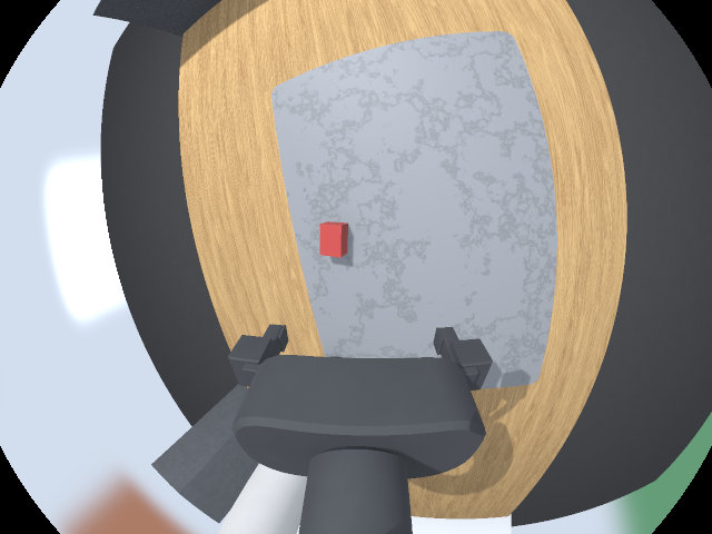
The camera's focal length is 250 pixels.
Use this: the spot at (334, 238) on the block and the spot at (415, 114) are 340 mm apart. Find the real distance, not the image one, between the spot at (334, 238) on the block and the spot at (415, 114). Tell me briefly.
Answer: 340 mm, going by the figure you gave.
